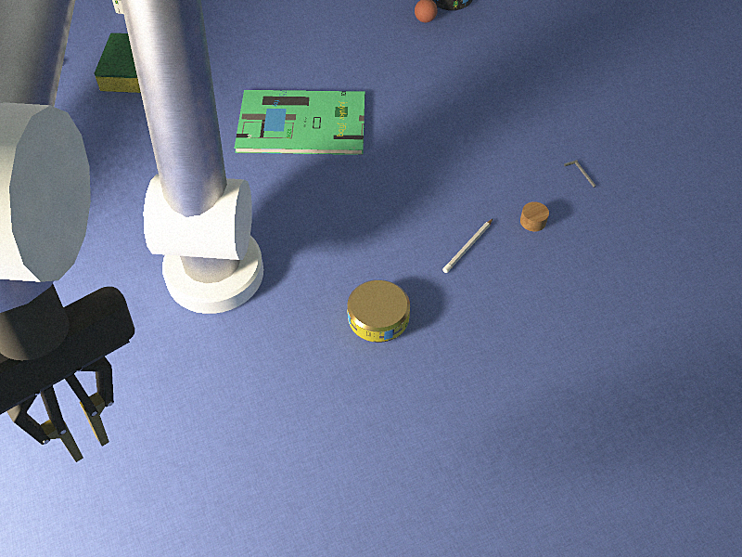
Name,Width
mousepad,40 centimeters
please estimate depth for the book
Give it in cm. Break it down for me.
True size ~ 20.7 cm
Edges: (239, 121), (363, 123)
Size in the image = sqrt((363 - 239)**2 + (123 - 121)**2) = 124 px
Focal length ~ 770 px
Distance = focal length * true size / size in the image = 770 * 20.7 / 124 = 128.5 cm
